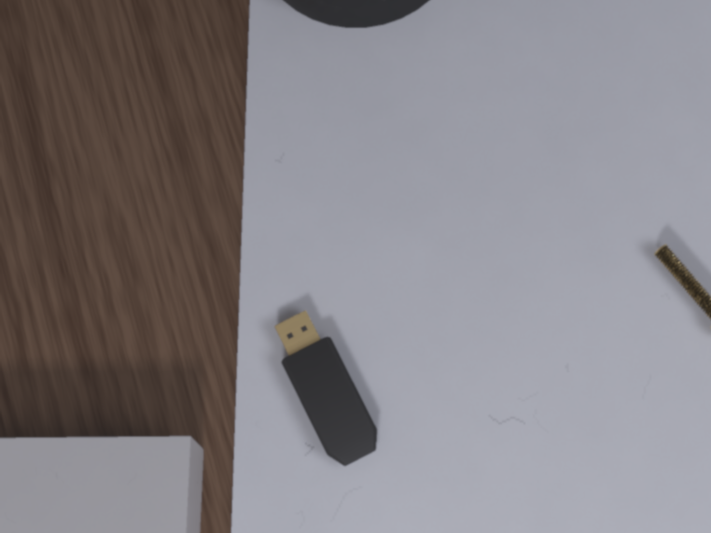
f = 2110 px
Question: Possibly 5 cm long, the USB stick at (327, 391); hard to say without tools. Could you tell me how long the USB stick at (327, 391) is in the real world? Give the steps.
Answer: Distance from the camera ≈ 71.1 cm
Endpoints: (290, 318), (359, 457)
Apparent size = √((359 − 290)² + (457 − 318)²) = 155 px
Actual size = distance from the camera × apparent size / focal length = 71.1 × 155 / 2110 = 5.2 cm
